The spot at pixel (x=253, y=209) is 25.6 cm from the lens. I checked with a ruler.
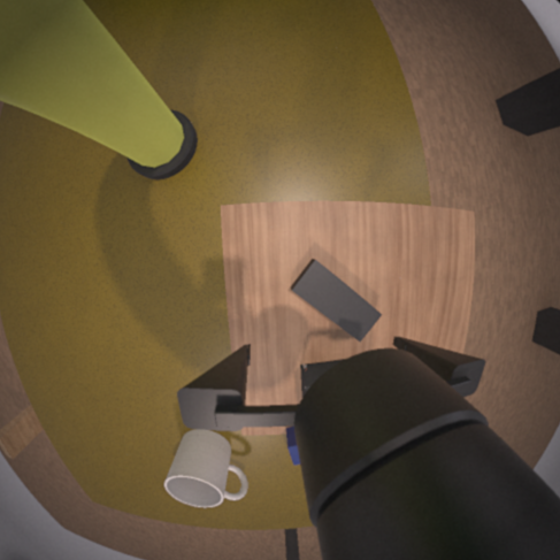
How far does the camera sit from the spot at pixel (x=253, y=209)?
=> 25.6 cm
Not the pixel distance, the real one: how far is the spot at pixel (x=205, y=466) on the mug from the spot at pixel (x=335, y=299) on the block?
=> 24.6 cm
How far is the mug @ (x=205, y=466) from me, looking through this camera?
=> 23.3 cm
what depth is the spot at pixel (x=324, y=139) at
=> 24.8 cm
